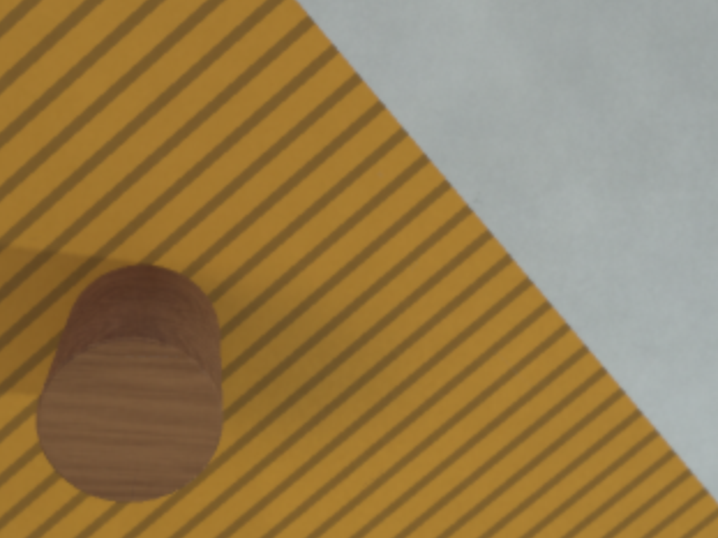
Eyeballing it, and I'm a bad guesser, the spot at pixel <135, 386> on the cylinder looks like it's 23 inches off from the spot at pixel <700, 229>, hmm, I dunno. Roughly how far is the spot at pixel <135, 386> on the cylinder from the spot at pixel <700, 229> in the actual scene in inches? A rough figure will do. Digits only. 6
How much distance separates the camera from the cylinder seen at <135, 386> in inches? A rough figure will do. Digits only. 8
